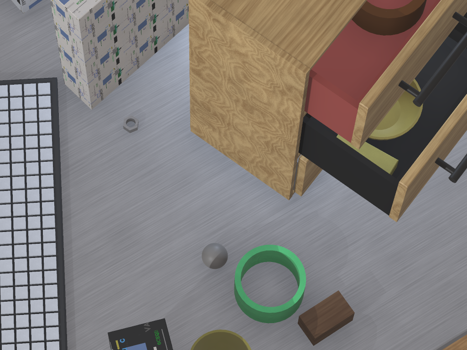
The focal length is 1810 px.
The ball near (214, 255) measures 0.03 m across.
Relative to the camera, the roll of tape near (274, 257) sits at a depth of 2.35 m.
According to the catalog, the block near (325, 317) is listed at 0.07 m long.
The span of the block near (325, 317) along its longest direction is 0.07 m.
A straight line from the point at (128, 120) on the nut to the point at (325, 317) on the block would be 0.4 m long.
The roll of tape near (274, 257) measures 0.09 m across.
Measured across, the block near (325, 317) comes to 0.04 m.
